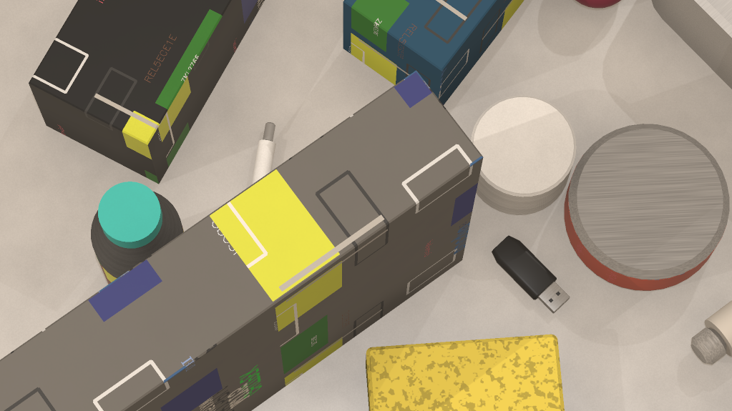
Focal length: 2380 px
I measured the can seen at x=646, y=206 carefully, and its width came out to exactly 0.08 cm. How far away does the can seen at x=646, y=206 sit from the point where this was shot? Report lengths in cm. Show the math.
0.08 cm can't be right, so I'll go by the picture.
Actual span ≈ 8.4 cm
Edges: (577, 165), (715, 248)
Span in pixels = sqrt((715 - 577)^2 + (248 - 165)^2) = 161 px
Distance = focal length * actual span / span in pixels = 2380 * 8.4 / 161 = 124.2 cm
